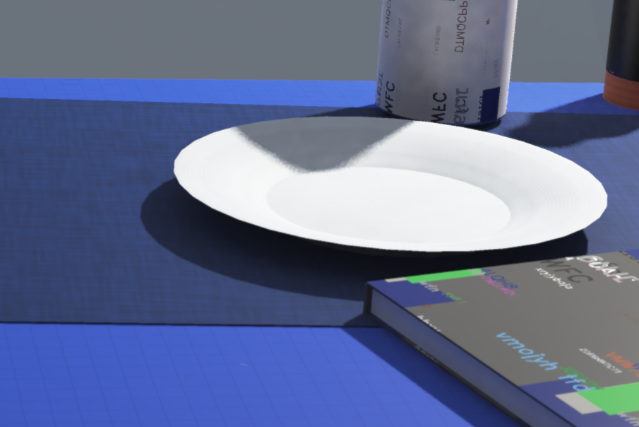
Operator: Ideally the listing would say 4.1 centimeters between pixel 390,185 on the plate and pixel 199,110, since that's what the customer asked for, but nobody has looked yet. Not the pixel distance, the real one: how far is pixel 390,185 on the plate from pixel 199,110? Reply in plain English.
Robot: The 3D distance between pixel 390,185 on the plate and pixel 199,110 comes to 14.6 centimeters.
